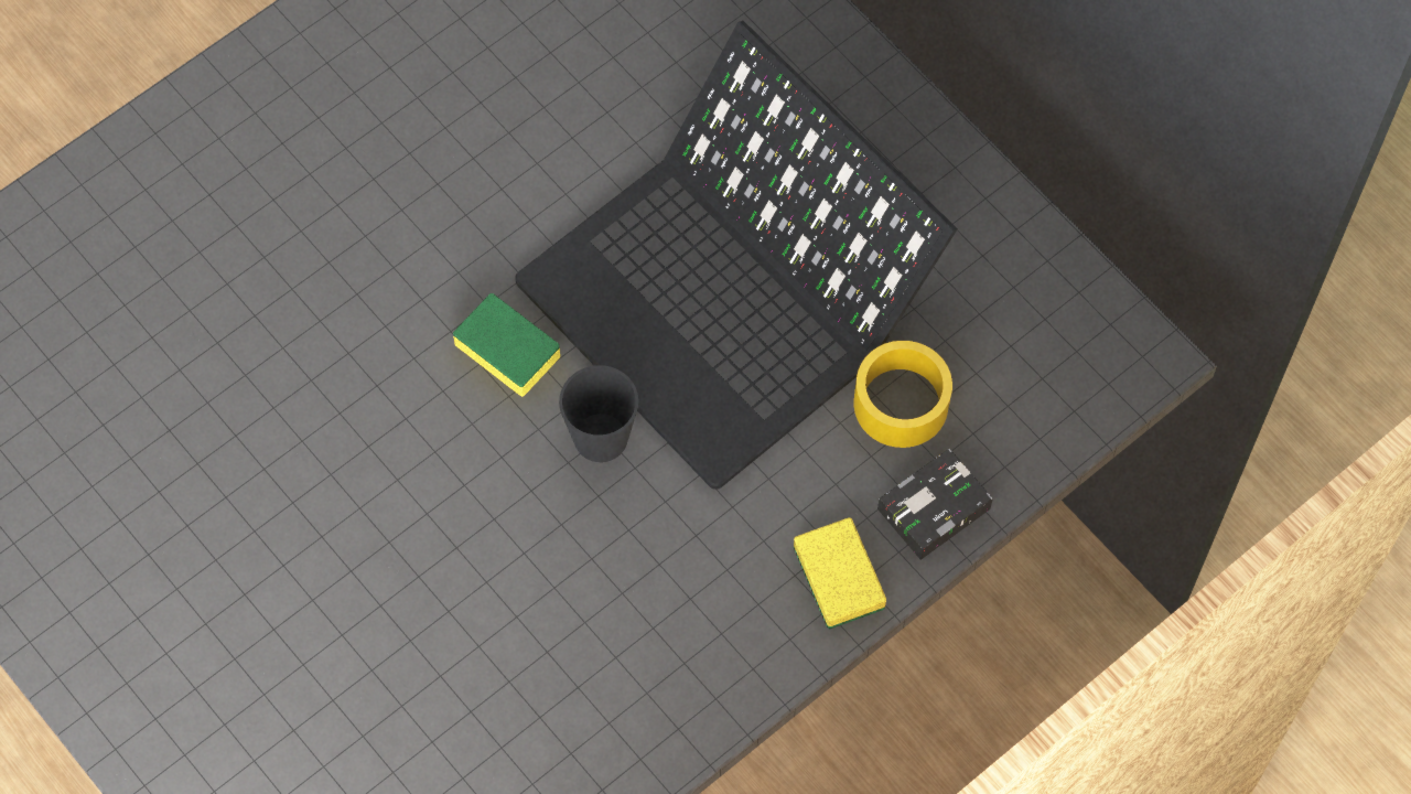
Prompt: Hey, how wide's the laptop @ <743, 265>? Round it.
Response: about 0.3 m

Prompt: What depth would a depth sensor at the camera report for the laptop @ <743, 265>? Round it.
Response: about 3.1 m

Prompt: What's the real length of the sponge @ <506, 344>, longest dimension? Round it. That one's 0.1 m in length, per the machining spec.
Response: 0.1 m

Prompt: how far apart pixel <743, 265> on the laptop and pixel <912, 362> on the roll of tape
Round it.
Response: about 0.2 m

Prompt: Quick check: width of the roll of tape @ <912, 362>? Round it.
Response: about 0.1 m

